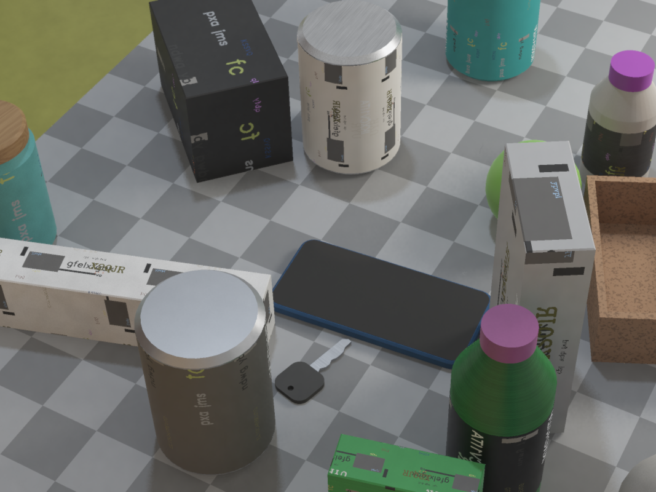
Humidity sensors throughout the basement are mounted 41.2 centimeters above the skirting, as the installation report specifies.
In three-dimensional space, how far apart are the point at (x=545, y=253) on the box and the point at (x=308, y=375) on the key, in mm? Roughly 212 mm.
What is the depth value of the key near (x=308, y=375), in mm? Roughly 838 mm.
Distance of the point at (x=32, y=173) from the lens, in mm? Roughly 872 mm.
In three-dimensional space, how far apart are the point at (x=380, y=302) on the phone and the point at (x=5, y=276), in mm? Roughly 245 mm.
